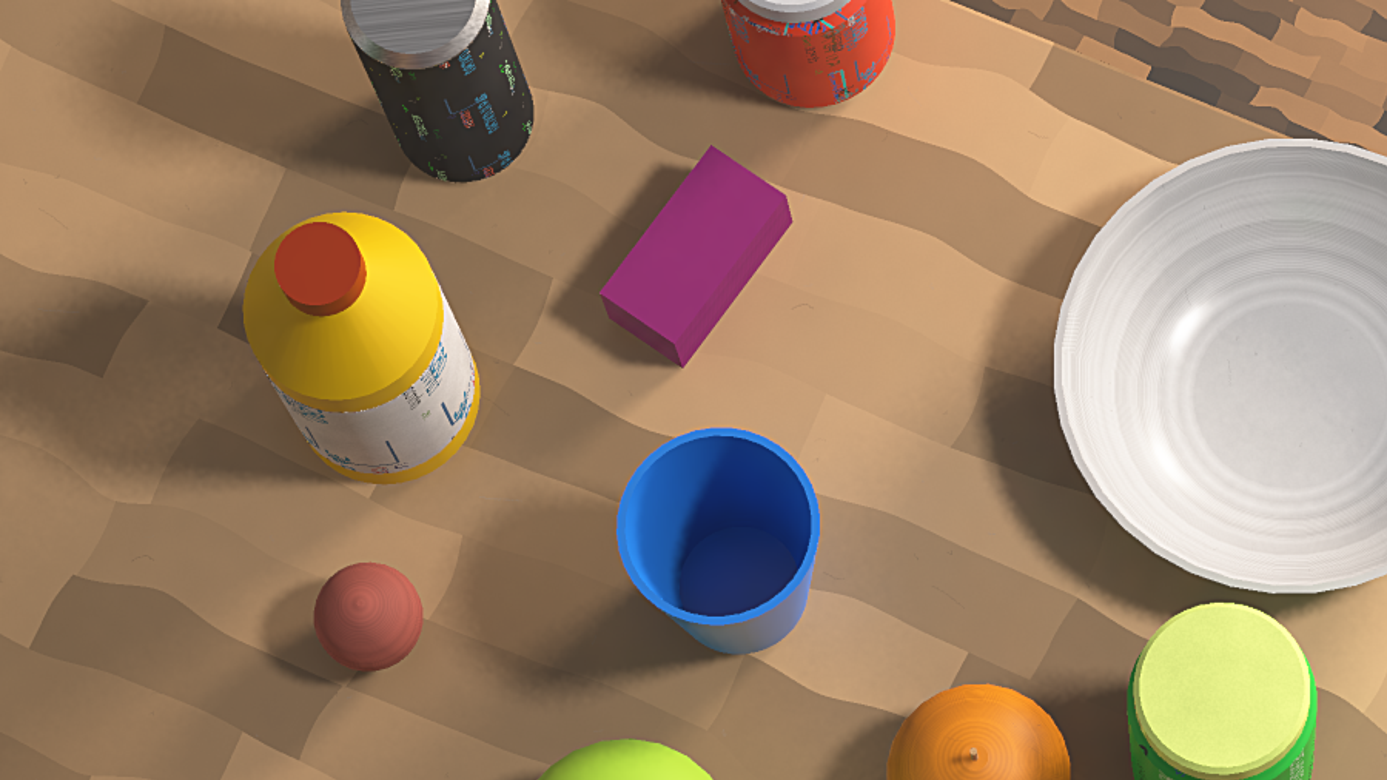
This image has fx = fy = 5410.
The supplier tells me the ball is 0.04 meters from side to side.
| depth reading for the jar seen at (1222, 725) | 1.88 meters |
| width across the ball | 0.04 meters |
